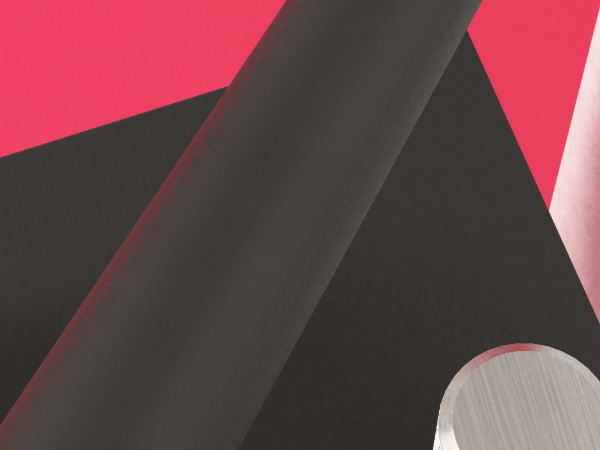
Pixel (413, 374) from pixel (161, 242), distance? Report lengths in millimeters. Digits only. 312
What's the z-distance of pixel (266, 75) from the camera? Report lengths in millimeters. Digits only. 449
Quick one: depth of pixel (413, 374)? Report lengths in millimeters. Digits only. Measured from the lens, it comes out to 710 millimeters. 710
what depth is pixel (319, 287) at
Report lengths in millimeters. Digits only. 428
